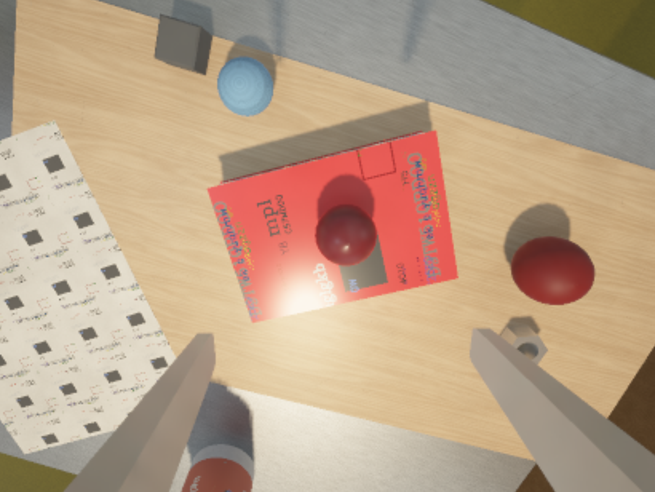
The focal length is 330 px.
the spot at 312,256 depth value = 10 inches.
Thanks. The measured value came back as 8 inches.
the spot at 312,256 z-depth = 8 inches.
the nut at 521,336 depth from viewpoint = 10 inches.
